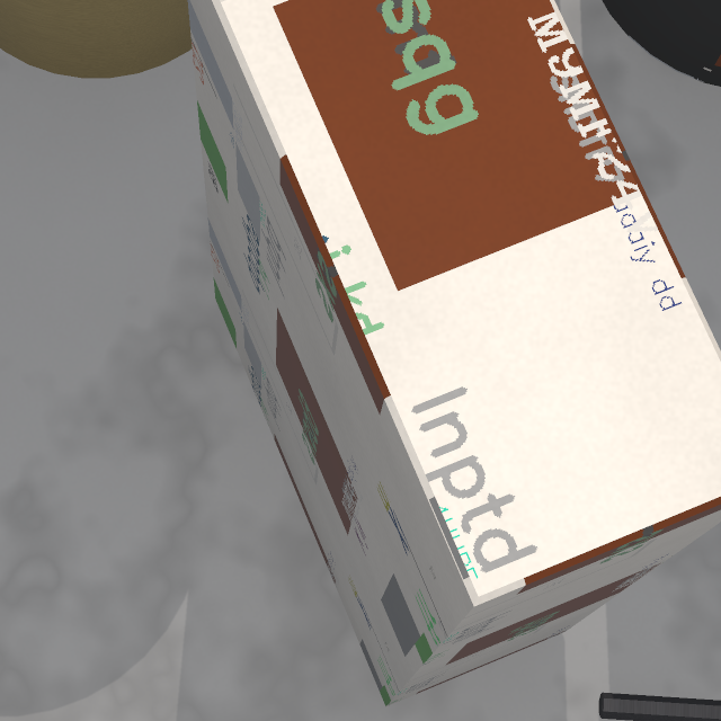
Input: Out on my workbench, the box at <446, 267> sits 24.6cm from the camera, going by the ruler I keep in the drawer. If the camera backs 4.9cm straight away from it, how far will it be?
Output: 29.5cm.
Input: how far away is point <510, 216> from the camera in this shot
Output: 24.8cm.
